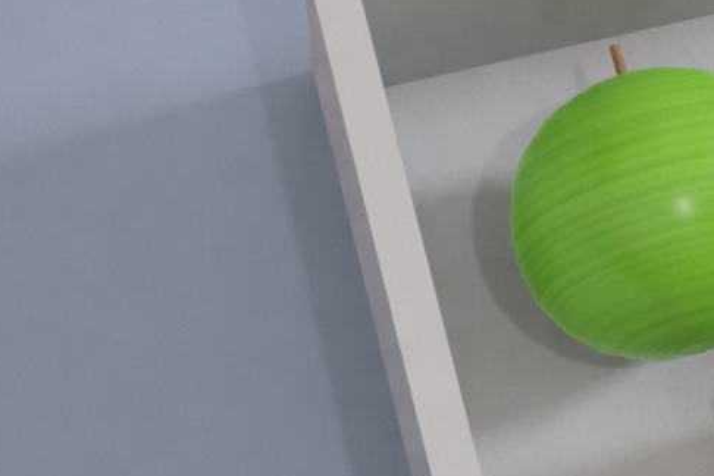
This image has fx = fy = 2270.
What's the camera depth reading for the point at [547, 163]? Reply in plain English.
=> The z-distance from the camera to the point at [547, 163] is 19 inches.
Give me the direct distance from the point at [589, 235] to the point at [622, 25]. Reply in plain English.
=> The direct distance between the point at [589, 235] and the point at [622, 25] works out to 4 inches.
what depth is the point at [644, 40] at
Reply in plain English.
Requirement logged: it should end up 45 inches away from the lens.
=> Relative to the camera, the point at [644, 40] sits at a depth of 22 inches.
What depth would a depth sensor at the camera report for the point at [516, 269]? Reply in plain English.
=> The point at [516, 269] sits 21 inches from the camera.
